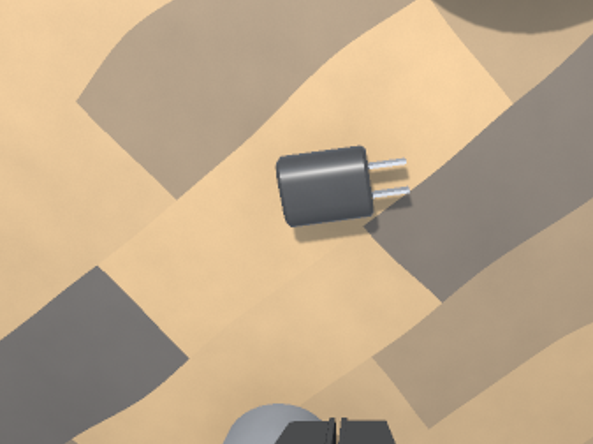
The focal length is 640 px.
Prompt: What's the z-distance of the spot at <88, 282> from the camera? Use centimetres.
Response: 32 cm

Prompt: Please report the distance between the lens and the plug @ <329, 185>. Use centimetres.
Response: 27.3 cm

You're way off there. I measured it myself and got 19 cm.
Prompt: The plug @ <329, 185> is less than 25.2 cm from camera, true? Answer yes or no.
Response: Yes

